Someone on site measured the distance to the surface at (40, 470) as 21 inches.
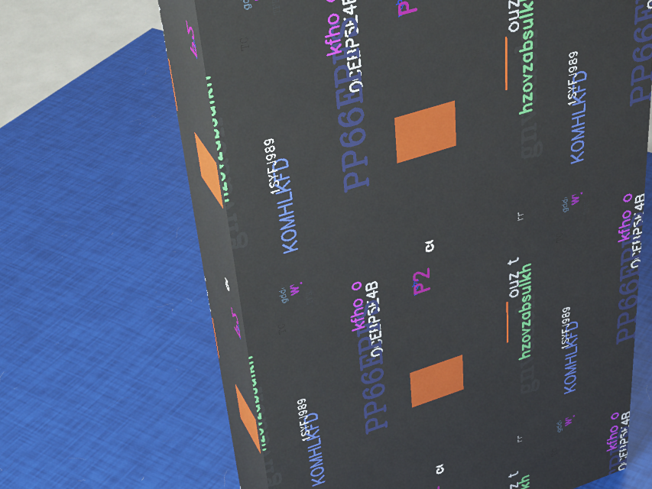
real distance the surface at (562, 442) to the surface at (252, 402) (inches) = 5
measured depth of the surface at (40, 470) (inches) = 21
